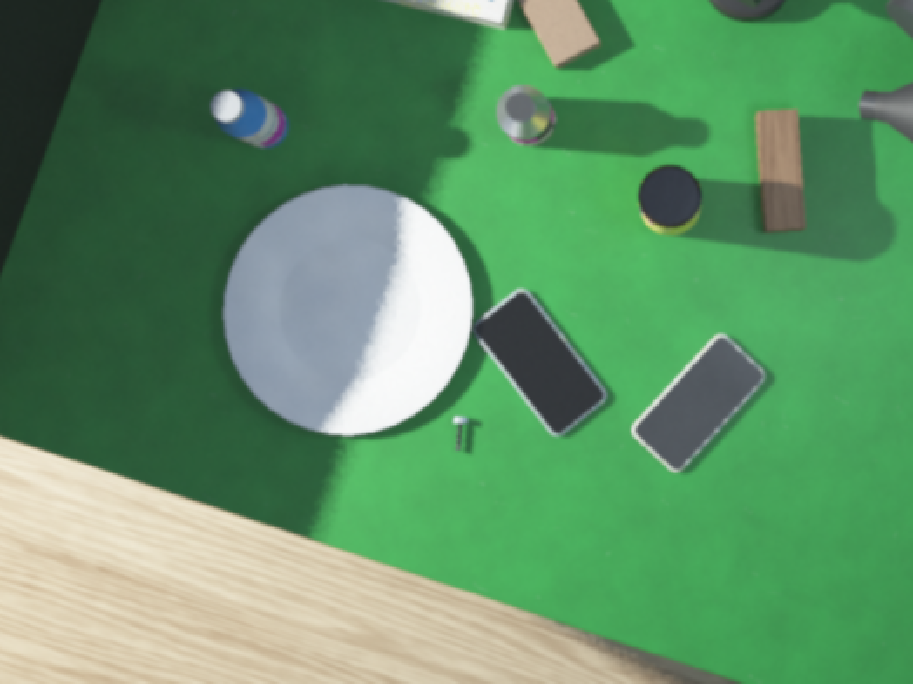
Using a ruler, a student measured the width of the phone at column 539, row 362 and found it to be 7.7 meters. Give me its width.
It looks closer to 0.07 meters, so I'd double-check that 7.7 meters.

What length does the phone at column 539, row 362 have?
Roughly 0.15 meters.

